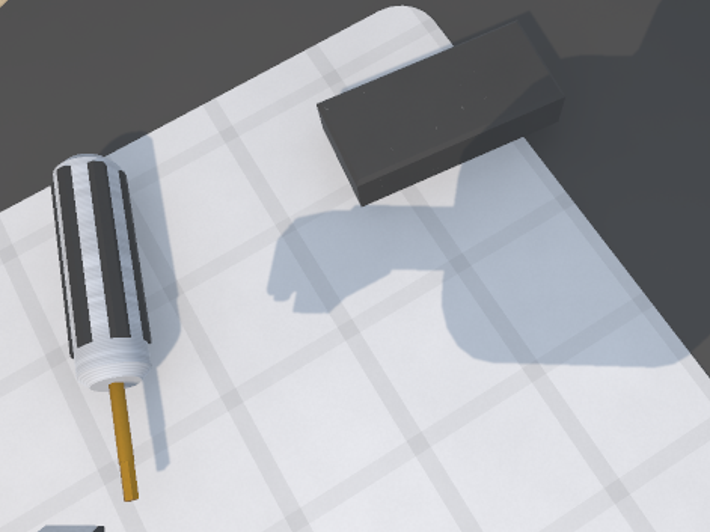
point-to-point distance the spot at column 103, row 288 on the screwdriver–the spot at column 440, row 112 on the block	108 mm
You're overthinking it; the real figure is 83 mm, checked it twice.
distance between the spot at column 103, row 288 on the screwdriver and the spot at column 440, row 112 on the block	83 mm
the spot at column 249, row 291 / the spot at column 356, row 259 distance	26 mm
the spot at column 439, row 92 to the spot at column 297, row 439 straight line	84 mm
